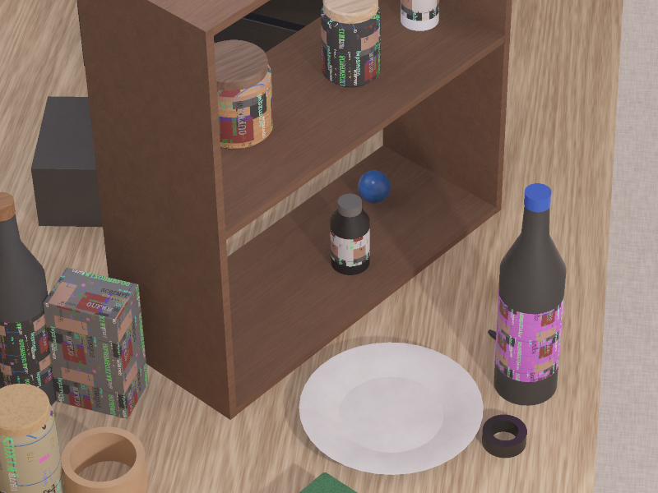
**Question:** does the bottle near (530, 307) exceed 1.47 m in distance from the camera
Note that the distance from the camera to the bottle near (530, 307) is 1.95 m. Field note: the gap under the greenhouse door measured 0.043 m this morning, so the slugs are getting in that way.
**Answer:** Yes.

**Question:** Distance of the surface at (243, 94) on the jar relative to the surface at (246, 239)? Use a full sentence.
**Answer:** Taking depth into account, the surface at (243, 94) on the jar and the surface at (246, 239) are 0.33 m apart.

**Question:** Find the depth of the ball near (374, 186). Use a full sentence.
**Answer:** The ball near (374, 186) sits 2.22 m from the camera.

